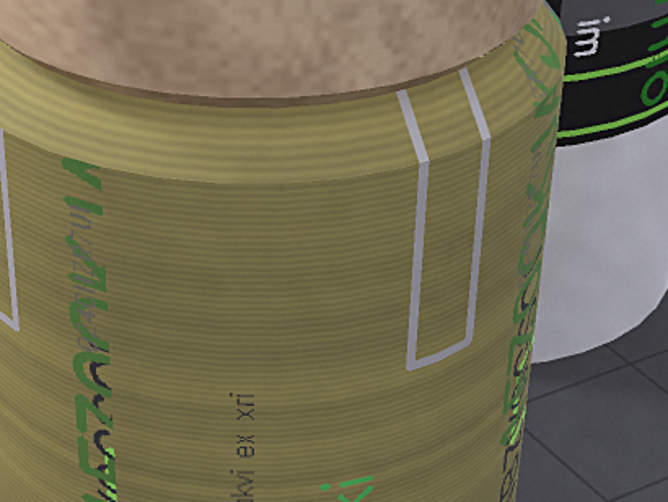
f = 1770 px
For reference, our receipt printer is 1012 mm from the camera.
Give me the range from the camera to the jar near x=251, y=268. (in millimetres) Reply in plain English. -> Approximately 158 mm.
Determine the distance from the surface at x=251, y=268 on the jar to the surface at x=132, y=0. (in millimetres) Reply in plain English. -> It's about 26 mm.
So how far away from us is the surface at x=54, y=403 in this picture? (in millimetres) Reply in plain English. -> Somewhere near 174 mm.
